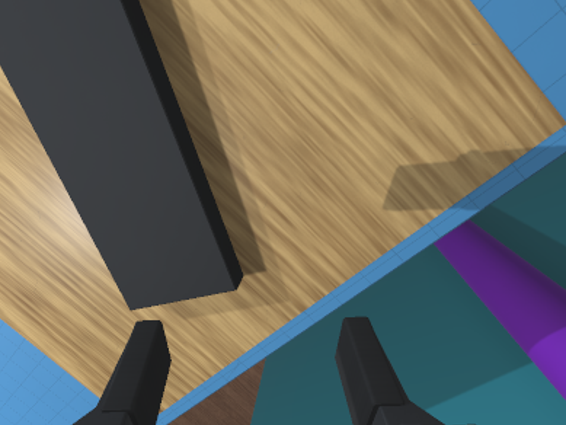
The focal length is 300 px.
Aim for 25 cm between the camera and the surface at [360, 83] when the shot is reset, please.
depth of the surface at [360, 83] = 18.6 cm
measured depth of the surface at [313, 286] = 22.9 cm
